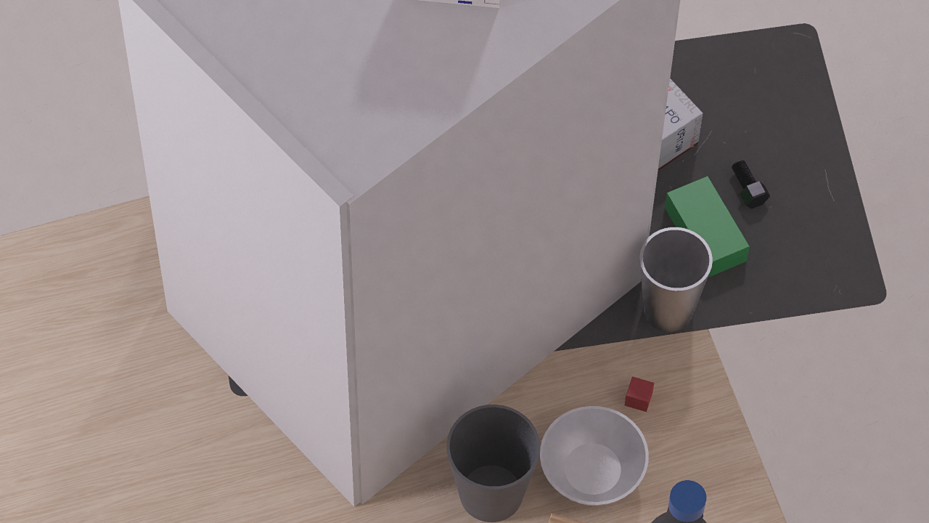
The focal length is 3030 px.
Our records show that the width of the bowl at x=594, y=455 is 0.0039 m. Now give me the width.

About 0.11 m, going by the photo. Is 0.0039 m a typo?

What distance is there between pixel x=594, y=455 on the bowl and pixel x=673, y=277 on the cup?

It comes to 0.21 m.

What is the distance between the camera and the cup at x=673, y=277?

It's about 3.1 m away.

